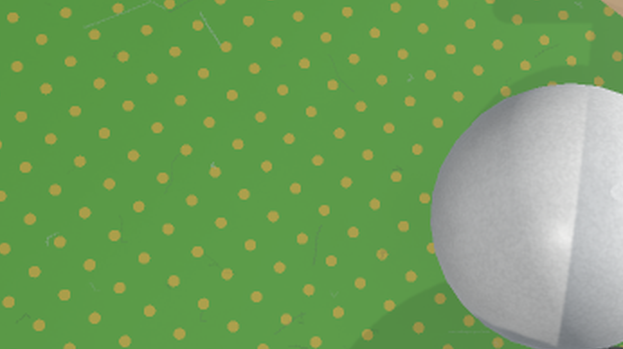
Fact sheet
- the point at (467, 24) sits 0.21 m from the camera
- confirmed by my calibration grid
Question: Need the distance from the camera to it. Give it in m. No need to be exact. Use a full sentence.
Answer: Relative to the camera, the point at (467, 24) sits at a depth of 0.21 m.

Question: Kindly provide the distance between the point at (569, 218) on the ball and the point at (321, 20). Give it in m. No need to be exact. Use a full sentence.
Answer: In the real scene, the point at (569, 218) on the ball and the point at (321, 20) are separated by 0.09 m, point to point.

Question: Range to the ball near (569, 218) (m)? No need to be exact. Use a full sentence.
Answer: The depth of the ball near (569, 218) is 0.14 m.

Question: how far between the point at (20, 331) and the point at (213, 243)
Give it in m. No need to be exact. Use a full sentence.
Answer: Going straight from the point at (20, 331) to the point at (213, 243) covers 0.05 m.

